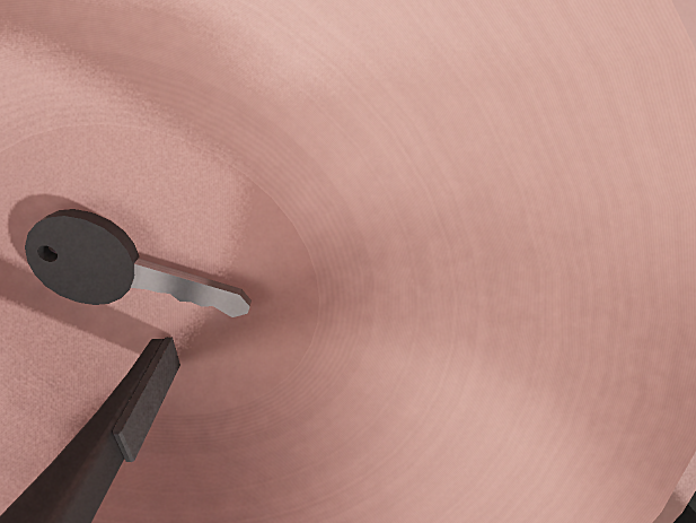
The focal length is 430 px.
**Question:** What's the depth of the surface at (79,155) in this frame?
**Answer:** approximately 3.2 inches

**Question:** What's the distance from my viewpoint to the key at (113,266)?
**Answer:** approximately 3.6 inches

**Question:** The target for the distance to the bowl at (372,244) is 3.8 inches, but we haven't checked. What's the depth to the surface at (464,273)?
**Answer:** approximately 3 inches

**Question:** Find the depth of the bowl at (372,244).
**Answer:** approximately 3.5 inches

